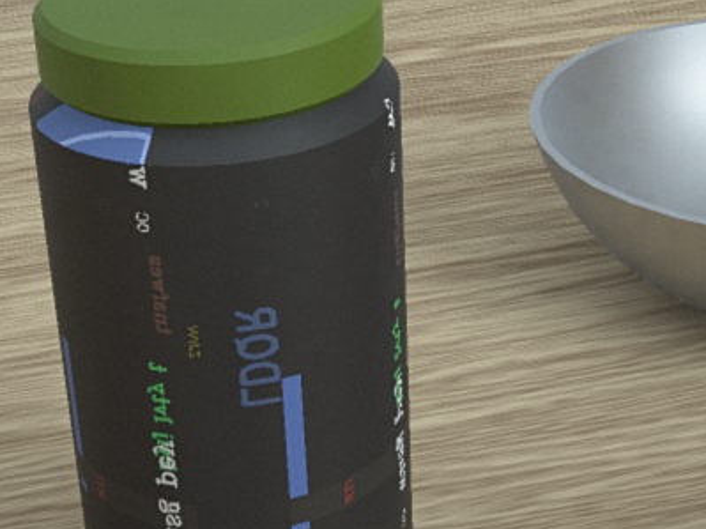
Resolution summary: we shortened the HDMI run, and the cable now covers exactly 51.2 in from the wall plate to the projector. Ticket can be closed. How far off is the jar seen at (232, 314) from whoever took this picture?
13.2 in
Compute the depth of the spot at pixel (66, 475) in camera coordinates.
18.6 in
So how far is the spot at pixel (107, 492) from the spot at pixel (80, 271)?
2 in
